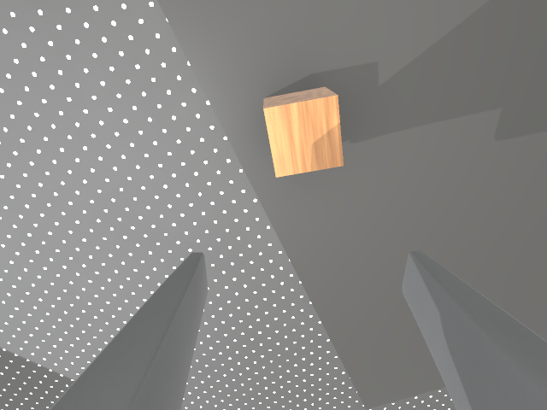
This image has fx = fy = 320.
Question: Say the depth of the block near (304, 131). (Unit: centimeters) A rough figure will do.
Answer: 14 cm.

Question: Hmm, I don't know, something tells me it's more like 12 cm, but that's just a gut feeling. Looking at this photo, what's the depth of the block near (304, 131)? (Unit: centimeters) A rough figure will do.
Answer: 14 cm.

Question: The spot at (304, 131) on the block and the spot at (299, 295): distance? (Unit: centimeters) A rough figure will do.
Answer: 12 cm.

